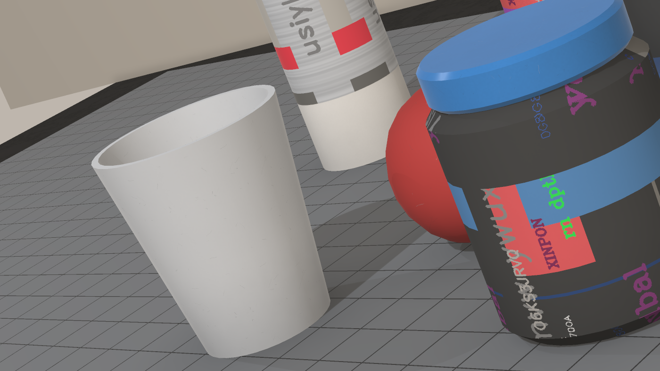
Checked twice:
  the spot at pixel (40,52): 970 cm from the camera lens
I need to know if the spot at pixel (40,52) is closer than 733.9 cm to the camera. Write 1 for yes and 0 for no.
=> 0
